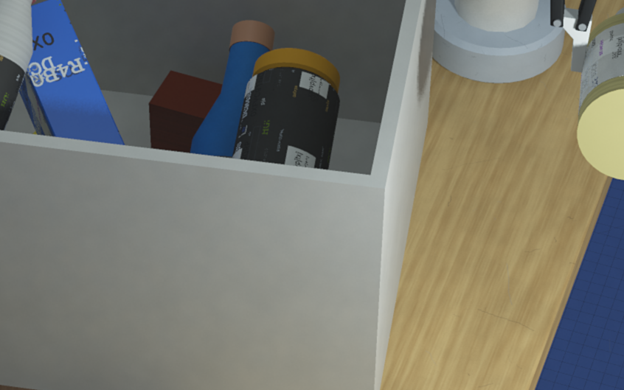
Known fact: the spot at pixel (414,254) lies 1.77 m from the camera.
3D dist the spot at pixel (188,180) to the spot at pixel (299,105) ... 0.19 m
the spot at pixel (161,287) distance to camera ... 1.56 m
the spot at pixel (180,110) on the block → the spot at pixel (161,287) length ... 0.28 m
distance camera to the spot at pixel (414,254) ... 1.77 m
